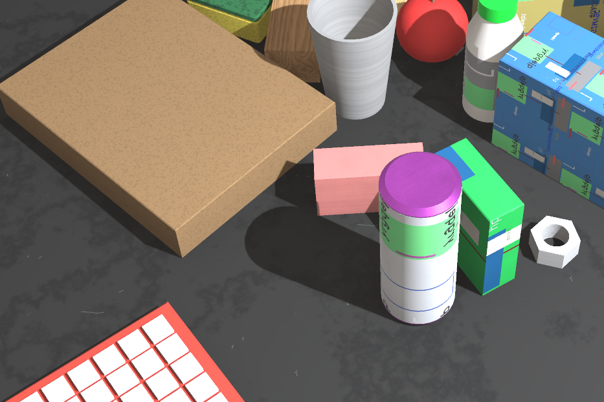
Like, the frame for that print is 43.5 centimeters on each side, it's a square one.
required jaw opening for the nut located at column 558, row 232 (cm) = 3.6
